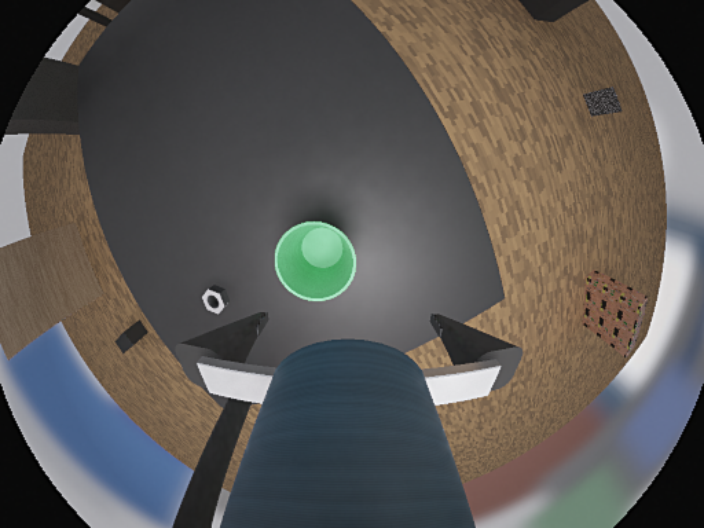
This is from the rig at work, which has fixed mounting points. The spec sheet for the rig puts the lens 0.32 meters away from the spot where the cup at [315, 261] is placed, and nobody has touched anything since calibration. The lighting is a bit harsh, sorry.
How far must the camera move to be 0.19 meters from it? 0.13 meters
